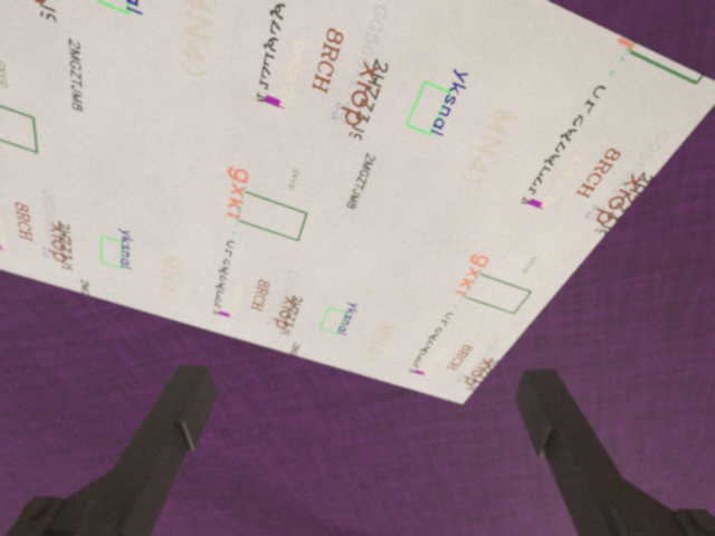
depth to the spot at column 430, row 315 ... 222 mm
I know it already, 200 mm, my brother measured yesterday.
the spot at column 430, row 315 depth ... 200 mm
